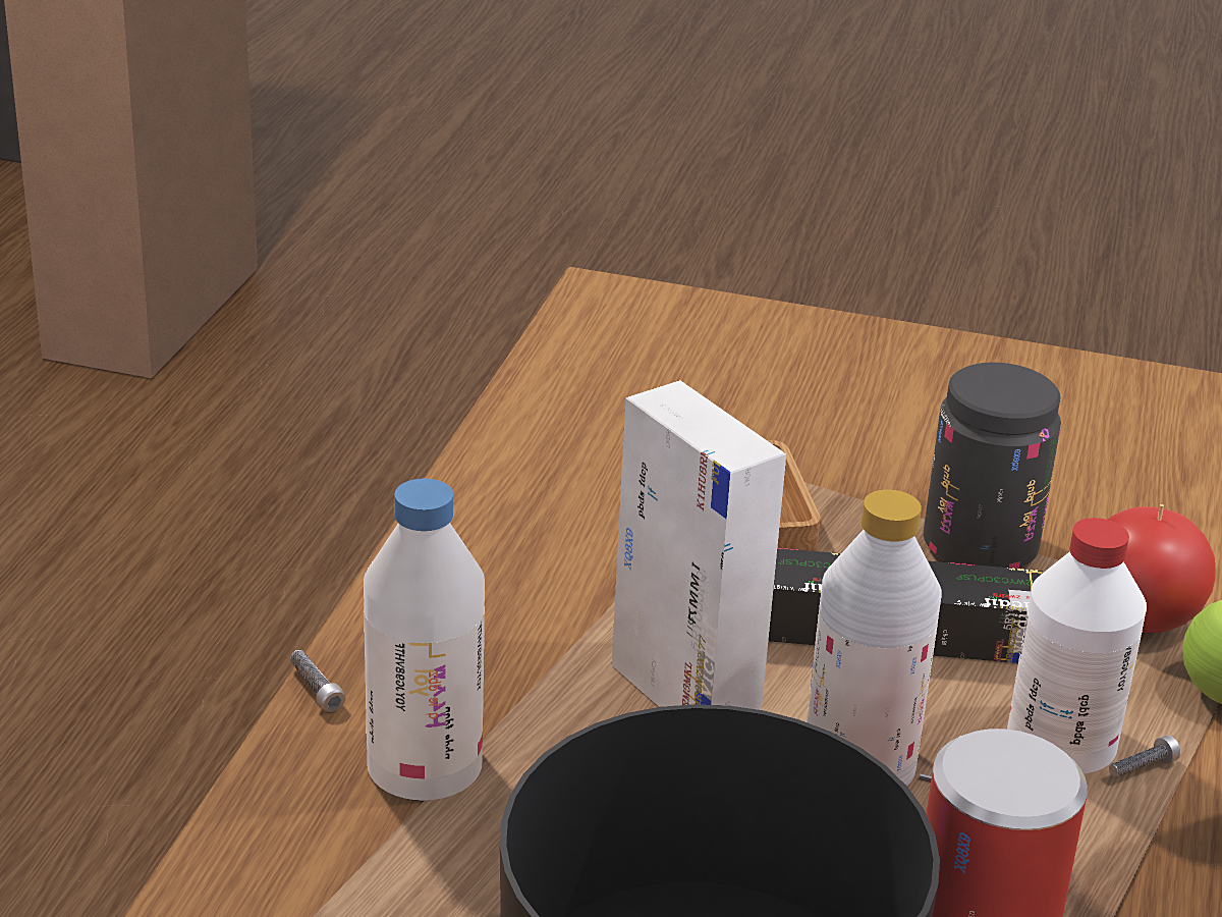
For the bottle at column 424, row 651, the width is 2.4 in.
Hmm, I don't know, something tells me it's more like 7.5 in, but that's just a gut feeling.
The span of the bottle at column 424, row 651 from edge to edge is 2.4 in.
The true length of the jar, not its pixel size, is 5 in.
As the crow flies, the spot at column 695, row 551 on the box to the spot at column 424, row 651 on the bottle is 6.3 in.
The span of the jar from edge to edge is 2.9 in.
